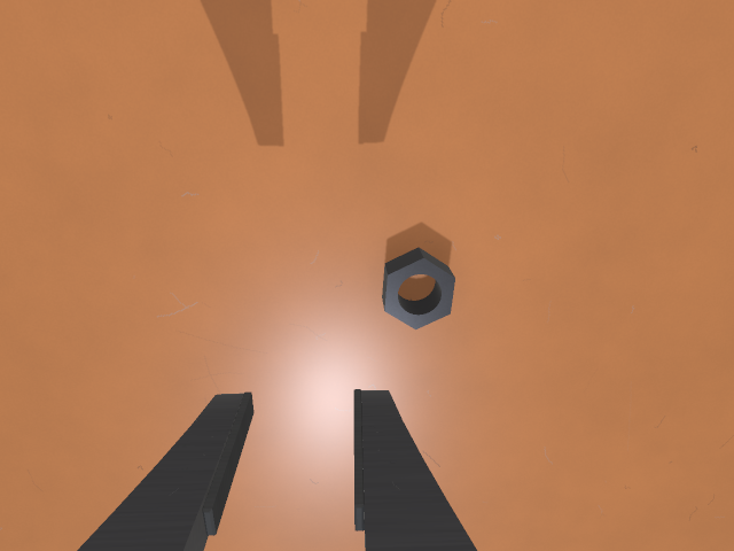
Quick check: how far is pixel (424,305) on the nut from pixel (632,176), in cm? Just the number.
9.3
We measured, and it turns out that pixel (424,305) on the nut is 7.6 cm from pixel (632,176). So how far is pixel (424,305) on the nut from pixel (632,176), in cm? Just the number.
7.6
